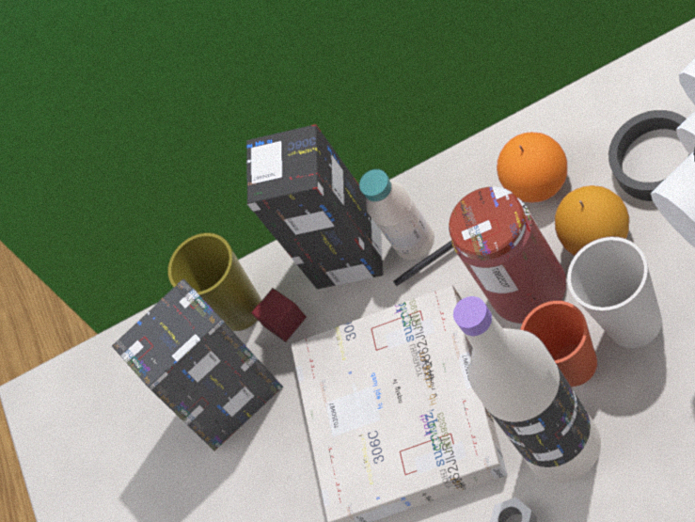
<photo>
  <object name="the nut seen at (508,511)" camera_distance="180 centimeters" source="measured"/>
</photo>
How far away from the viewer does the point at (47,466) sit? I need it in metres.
Depth: 2m.
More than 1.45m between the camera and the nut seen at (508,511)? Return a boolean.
True
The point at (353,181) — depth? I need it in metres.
The depth is 1.93m.
